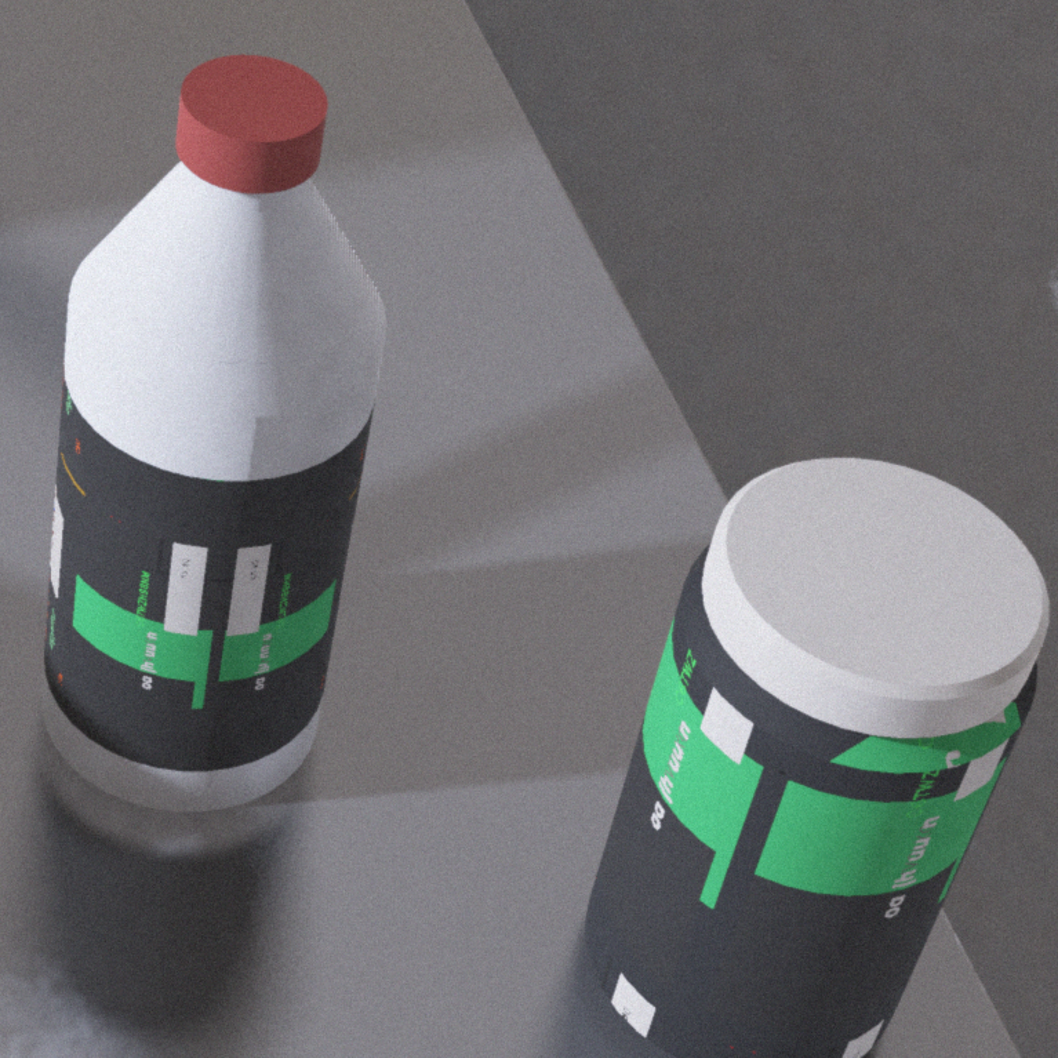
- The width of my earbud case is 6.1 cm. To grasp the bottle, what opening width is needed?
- 6.7 cm
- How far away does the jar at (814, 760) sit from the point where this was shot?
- 53.3 cm
